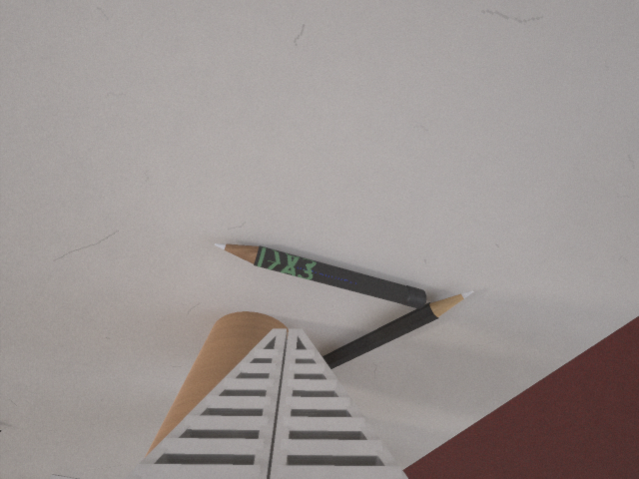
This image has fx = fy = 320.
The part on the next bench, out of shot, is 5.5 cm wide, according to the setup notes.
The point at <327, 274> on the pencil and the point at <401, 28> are 9.7 cm apart.
